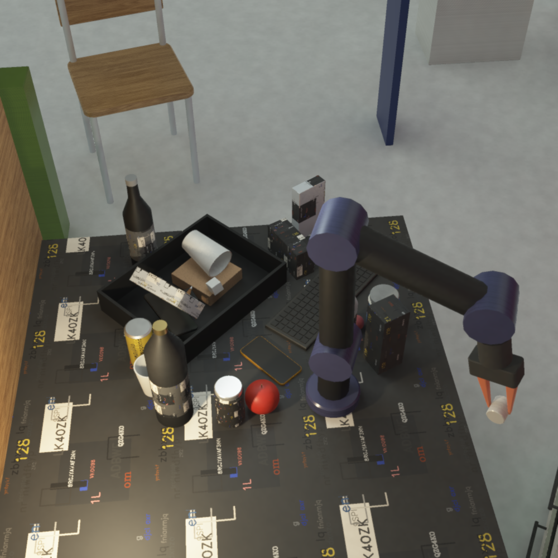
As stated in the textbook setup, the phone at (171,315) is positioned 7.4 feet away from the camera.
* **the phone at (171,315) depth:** 7.4 feet.
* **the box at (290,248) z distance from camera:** 7.9 feet.
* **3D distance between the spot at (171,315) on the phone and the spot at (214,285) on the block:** 0.5 feet.
